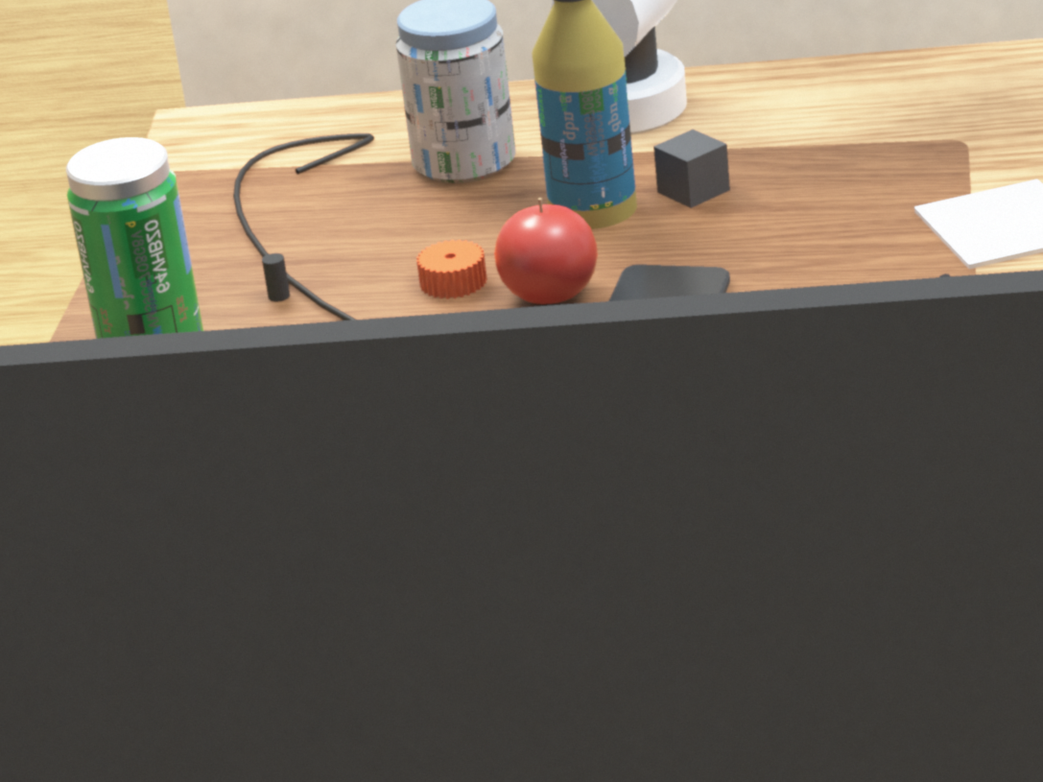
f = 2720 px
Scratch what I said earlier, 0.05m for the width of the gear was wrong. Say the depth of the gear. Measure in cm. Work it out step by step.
Physical size ~ 4.6 cm
Edge pixels: (419, 273), (484, 265)
Size in the image = sqrt((484 - 419)**2 + (273 - 265)**2) = 65 px
Distance from the camera = focal length * physical size / size in the image = 2720 * 4.6 / 65 = 192.5 cm
